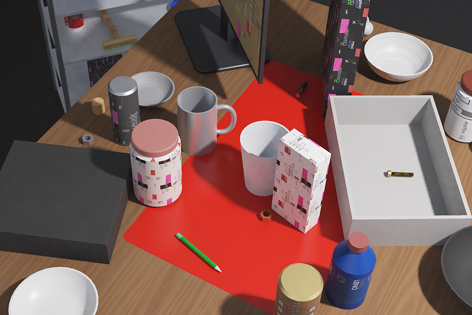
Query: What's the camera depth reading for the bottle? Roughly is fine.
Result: Roughly 44 inches
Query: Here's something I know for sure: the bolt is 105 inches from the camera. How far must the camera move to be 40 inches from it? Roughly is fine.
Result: 65 inches
